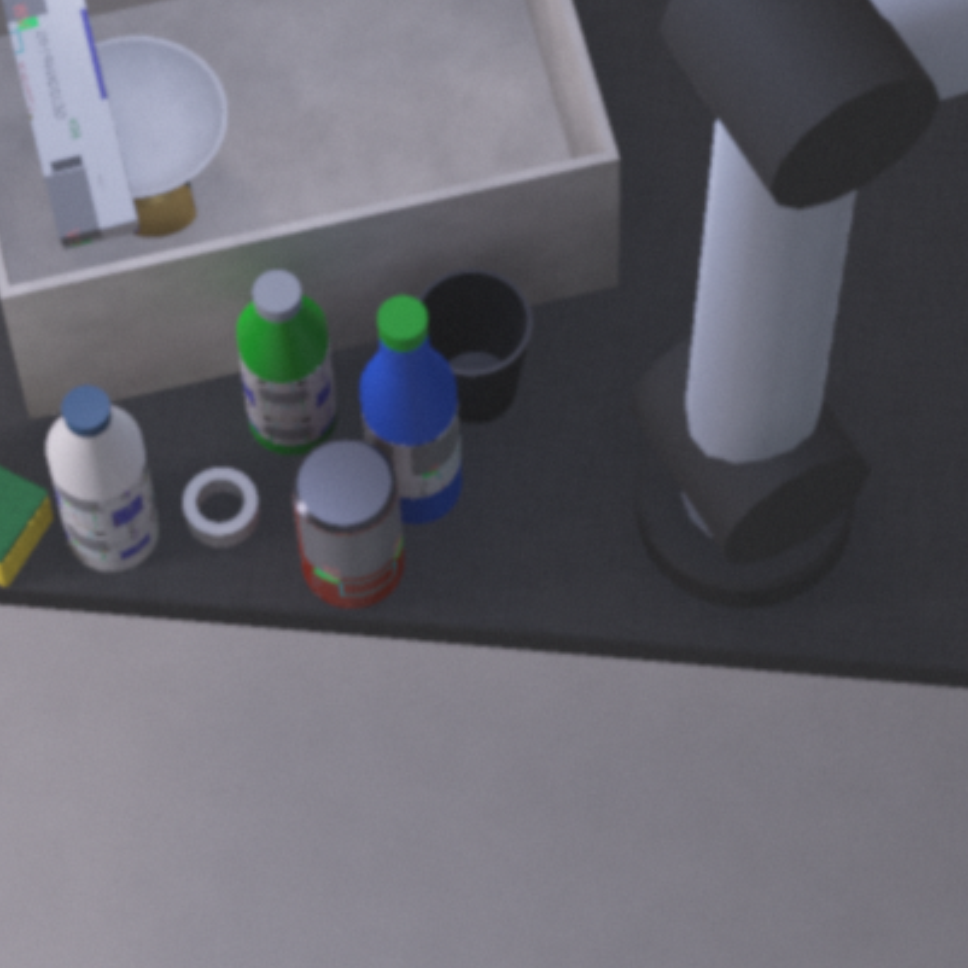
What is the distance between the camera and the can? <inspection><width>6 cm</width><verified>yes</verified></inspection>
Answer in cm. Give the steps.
Real size ≈ 6.0 cm (given)
Opposite edges: (298, 528), (399, 518)
Size in the image = √((399 - 298)² + (528 - 518)²) = 101 px
Focal length ≈ 4590 px
Depth = focal length · real size / size in the image = 4590 · 6.0 / 101 = 272.7 cm
